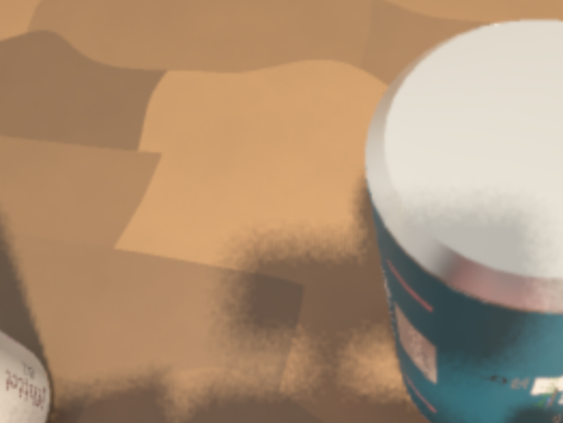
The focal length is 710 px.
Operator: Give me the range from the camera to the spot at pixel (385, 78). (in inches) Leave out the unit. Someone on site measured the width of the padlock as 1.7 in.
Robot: 11.7
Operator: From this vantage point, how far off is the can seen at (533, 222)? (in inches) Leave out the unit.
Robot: 4.6
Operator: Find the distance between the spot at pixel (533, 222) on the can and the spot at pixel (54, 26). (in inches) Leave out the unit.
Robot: 11.5
